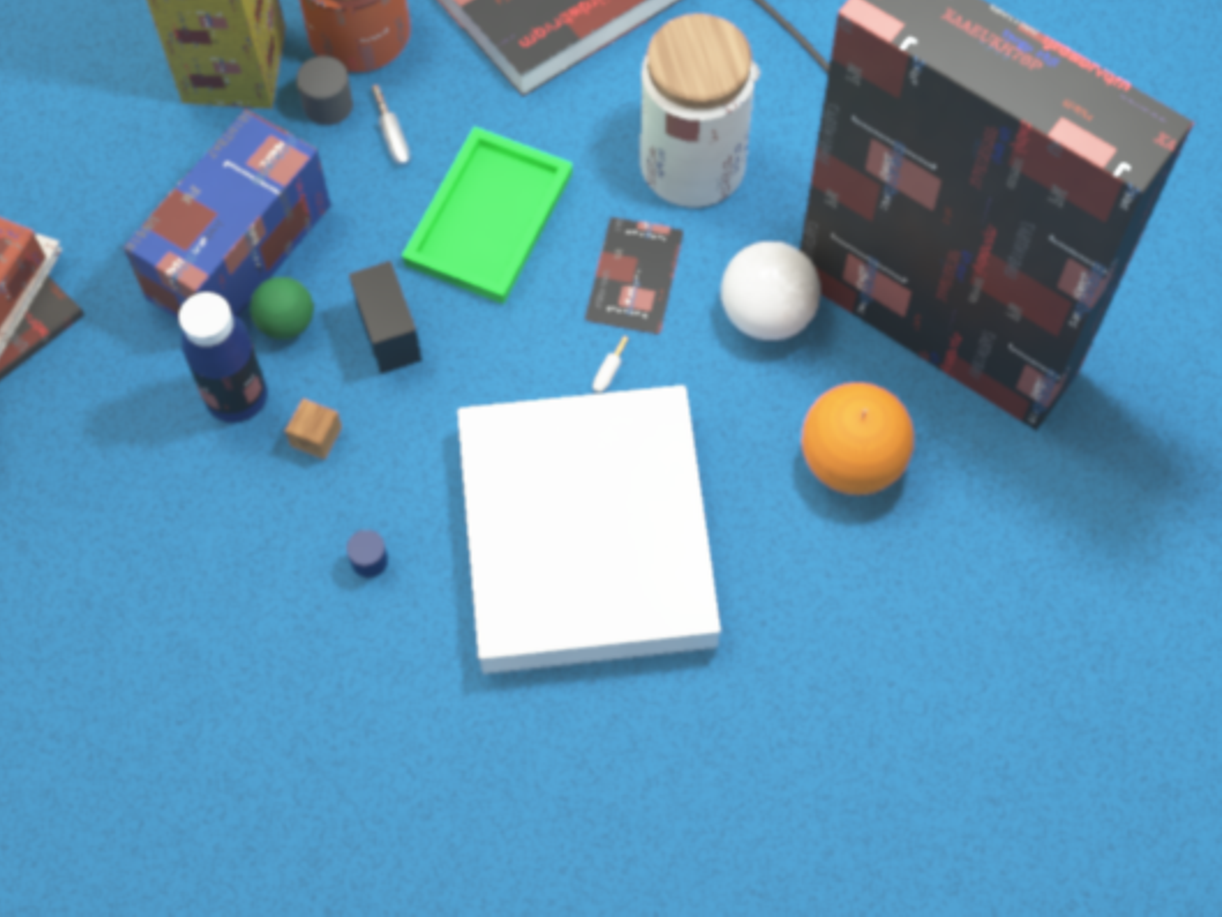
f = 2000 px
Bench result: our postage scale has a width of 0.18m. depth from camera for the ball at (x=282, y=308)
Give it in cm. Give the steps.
Real size ≈ 4.1 cm
Endpoints: (250, 308), (313, 308)
Apparent size = 313 - 250 = 63 px
Distance = focal length · real size / apparent size = 2000 · 4.1 / 63 = 130.2 cm
